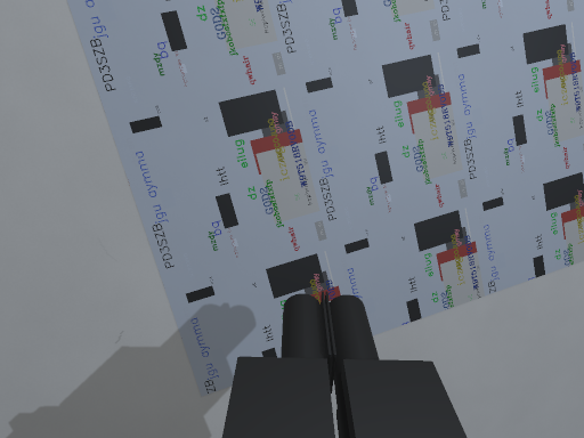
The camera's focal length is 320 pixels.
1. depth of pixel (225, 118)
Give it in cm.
~15.6 centimetres
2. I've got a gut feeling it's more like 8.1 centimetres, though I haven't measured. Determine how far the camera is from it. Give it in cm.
~15.6 centimetres
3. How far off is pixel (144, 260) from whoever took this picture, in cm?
~15.6 centimetres
